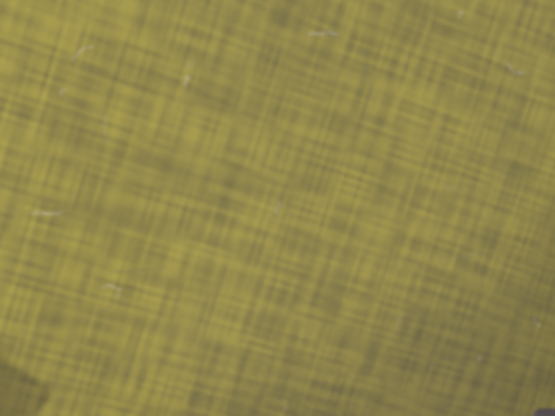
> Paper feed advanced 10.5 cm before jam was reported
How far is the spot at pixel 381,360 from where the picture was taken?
44.2 cm, roughly.
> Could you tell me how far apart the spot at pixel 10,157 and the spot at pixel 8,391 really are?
roughly 9.3 cm
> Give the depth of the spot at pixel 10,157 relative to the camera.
It's about 36.6 cm away.
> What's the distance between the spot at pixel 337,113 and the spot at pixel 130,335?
12.5 cm or so.
